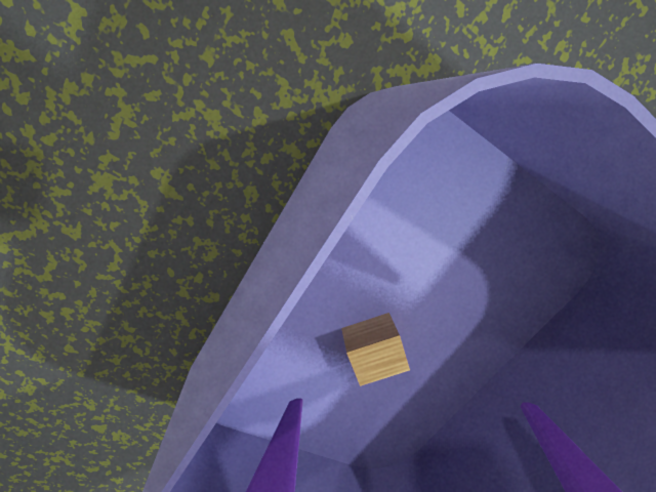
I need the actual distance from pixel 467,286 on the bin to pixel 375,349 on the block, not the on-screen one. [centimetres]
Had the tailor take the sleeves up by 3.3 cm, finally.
6
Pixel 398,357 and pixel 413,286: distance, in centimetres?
3.6
